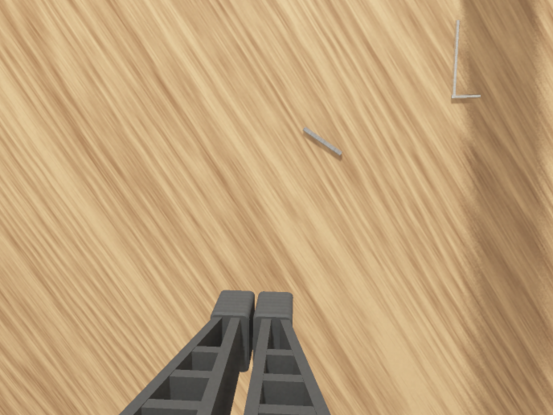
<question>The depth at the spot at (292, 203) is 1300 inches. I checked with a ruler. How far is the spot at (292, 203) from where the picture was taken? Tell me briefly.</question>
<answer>1300 inches can't be right. It looks like about 15.8 inches.</answer>
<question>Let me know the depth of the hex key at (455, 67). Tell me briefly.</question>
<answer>Roughly 14.1 inches from the viewpoint.</answer>
